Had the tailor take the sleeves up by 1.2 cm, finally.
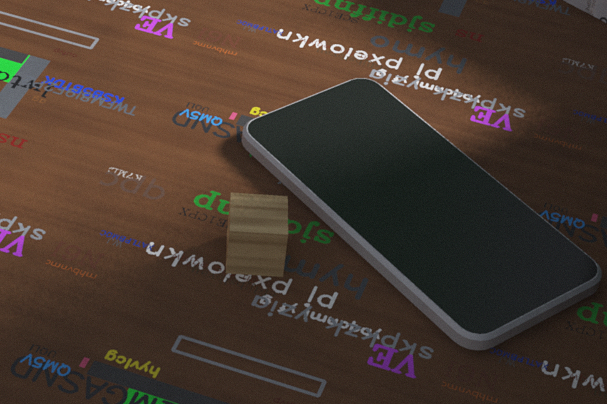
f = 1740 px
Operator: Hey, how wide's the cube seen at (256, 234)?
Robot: 2 cm
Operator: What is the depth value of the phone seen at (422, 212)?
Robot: 68 cm
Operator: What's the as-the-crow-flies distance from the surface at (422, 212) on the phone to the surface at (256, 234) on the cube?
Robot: 7 cm
